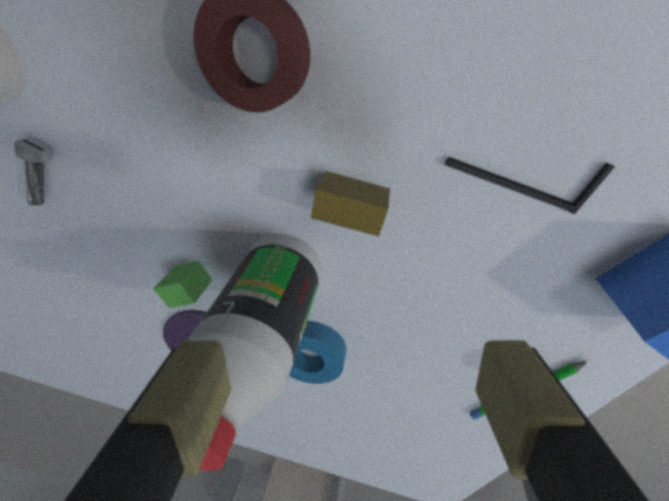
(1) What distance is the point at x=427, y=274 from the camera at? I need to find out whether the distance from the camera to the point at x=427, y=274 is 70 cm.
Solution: around 24.3 cm
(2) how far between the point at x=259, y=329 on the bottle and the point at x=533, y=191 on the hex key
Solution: around 17.7 cm
